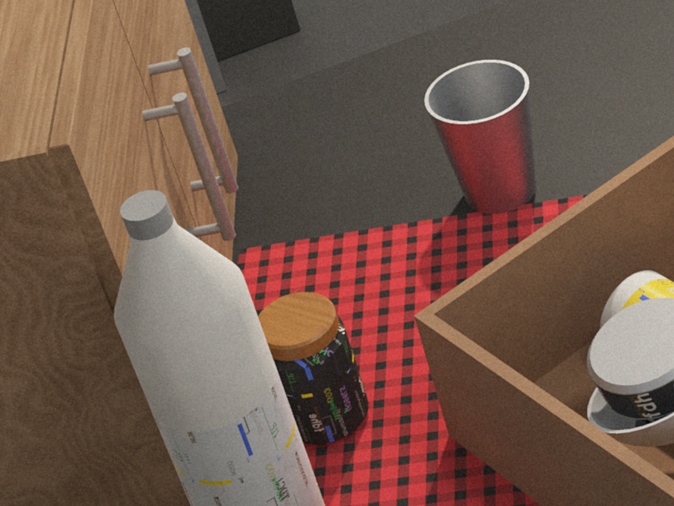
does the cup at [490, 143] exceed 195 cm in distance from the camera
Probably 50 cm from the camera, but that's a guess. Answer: No.
